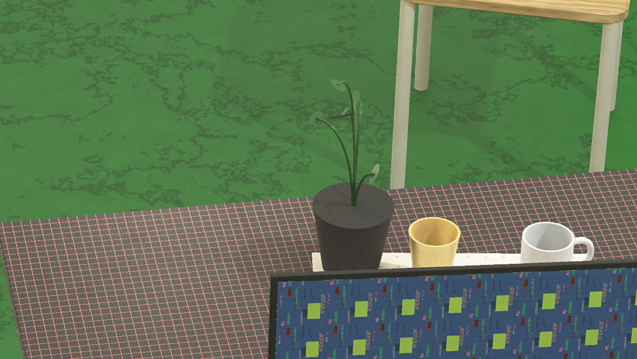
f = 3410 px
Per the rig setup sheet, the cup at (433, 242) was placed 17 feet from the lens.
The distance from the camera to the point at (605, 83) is 21 feet.
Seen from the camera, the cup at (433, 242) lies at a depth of 17 feet.
